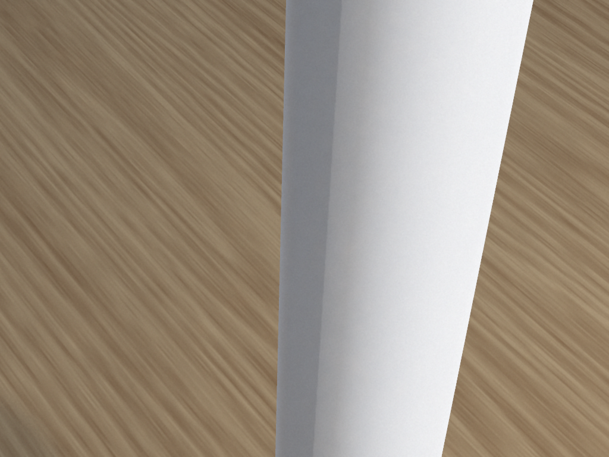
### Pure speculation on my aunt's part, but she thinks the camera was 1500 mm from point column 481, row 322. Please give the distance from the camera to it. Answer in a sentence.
Point column 481, row 322 is at a depth of 800 mm.

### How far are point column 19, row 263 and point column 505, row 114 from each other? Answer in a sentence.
The straight-line distance between point column 19, row 263 and point column 505, row 114 is 672 mm.

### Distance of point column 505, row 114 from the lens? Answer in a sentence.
Relative to the camera, point column 505, row 114 sits at a depth of 211 mm.

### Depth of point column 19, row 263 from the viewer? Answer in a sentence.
Point column 19, row 263 is at a depth of 831 mm.

